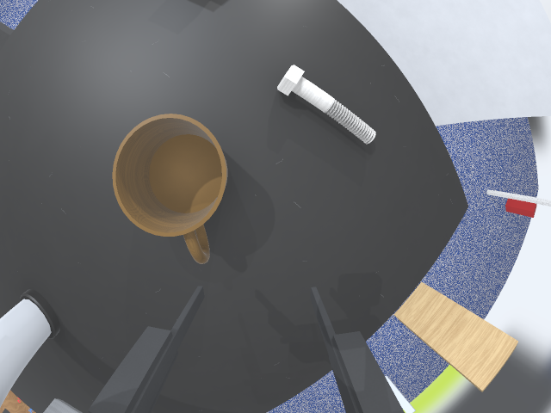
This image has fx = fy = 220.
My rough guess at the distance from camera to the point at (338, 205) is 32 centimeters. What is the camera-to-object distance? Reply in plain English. The point at (338, 205) sits 25 centimeters from the camera.
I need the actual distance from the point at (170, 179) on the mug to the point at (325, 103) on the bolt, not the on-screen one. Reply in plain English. As the crow flies, the point at (170, 179) on the mug to the point at (325, 103) on the bolt is 17.5 centimeters.
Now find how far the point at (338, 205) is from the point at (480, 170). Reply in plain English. From the point at (480, 170) to the point at (338, 205) it is 236.6 centimeters.
